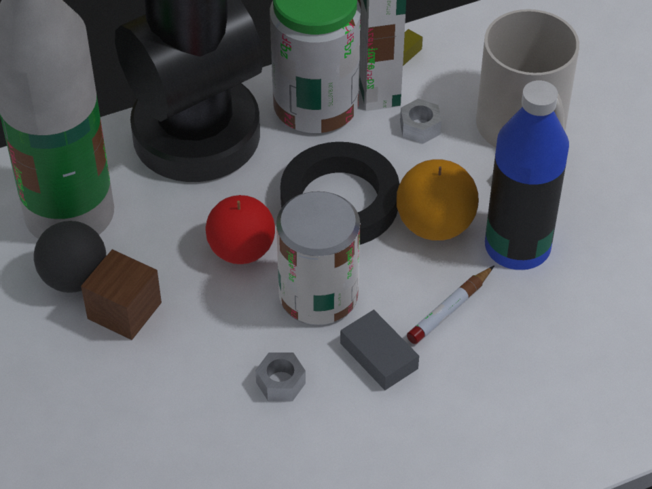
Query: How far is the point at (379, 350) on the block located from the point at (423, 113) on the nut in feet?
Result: 1 foot
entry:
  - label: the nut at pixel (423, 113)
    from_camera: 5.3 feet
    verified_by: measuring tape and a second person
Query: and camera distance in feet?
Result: 5.3 feet
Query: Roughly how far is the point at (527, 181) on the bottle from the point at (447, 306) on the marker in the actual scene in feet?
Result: 0.5 feet
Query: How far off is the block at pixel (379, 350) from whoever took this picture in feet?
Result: 4.6 feet
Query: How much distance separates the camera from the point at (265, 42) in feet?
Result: 8.4 feet
